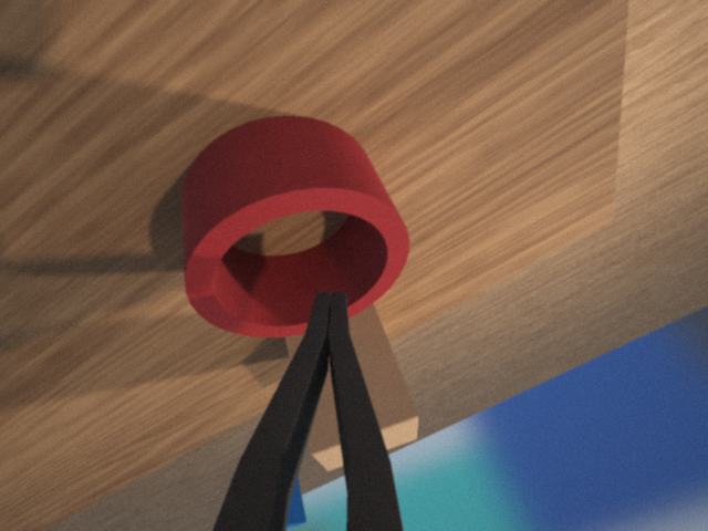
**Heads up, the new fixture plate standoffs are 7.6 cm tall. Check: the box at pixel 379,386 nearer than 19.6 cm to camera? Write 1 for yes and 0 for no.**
0

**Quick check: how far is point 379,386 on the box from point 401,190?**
12.2 cm

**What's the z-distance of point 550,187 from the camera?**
25.2 cm

